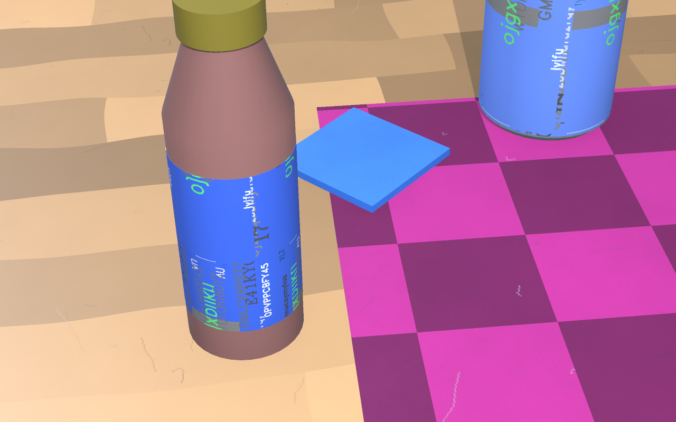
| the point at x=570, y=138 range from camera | 54.5 centimetres |
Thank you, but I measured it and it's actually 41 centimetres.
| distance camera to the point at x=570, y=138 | 41 centimetres |
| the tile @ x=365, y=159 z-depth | 39.7 centimetres |
